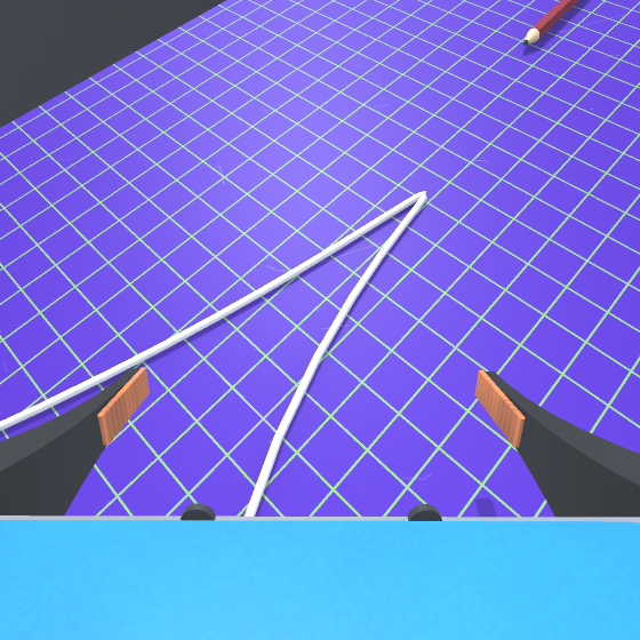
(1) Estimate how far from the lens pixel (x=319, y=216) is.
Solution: ~8.6 inches
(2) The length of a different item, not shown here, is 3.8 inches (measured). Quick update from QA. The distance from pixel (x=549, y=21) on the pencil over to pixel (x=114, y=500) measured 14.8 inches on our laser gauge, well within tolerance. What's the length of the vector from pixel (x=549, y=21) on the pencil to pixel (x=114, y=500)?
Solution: 14.8 inches
